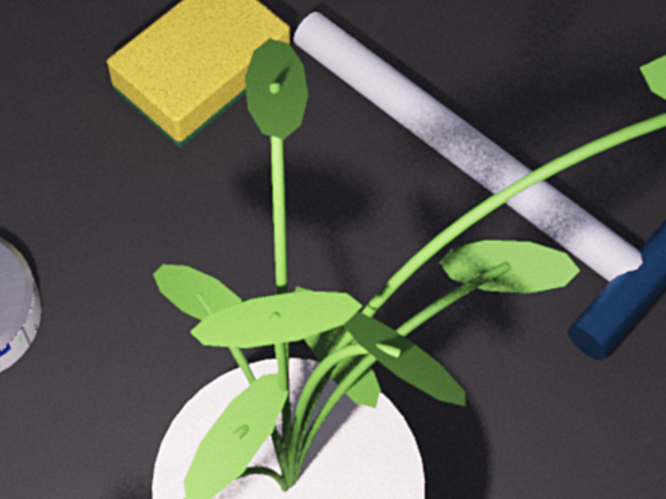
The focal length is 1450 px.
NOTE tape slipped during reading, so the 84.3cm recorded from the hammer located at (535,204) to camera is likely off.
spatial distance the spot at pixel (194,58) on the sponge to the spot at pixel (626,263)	29.2cm.
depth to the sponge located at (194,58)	90.2cm.
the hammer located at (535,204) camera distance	87.1cm.
